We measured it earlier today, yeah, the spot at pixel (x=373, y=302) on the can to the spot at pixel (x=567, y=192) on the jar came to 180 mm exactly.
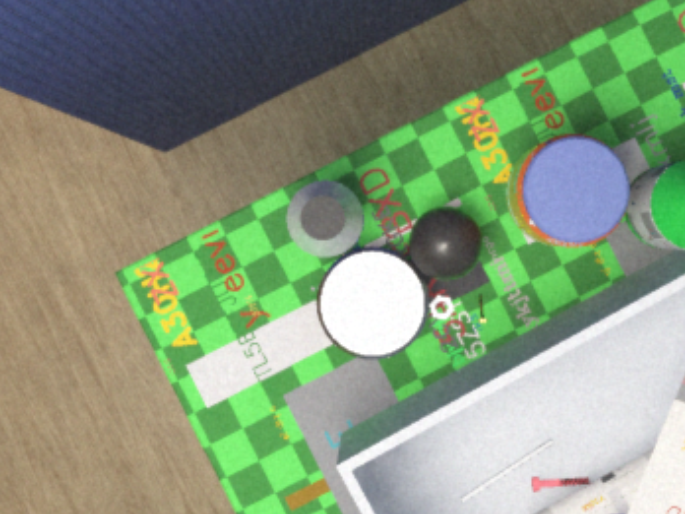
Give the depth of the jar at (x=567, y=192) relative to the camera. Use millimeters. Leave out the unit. 1101
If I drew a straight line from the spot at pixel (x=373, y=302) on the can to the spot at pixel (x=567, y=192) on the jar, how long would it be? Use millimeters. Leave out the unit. 180
